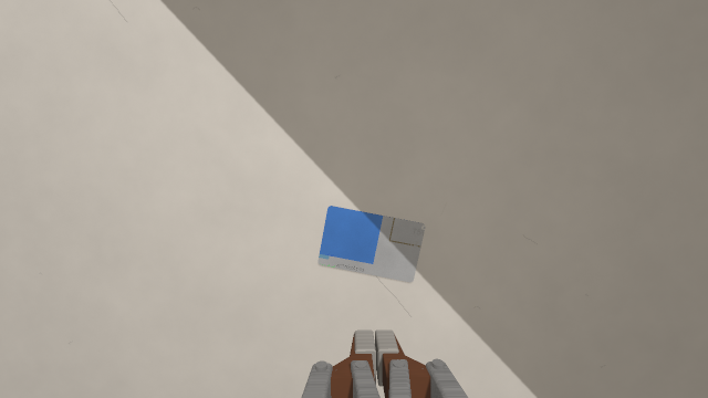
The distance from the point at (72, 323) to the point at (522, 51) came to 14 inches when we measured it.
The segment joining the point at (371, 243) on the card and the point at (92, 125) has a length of 7.9 inches.
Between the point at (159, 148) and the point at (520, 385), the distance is 11.6 inches.
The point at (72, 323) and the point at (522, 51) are 14 inches apart.
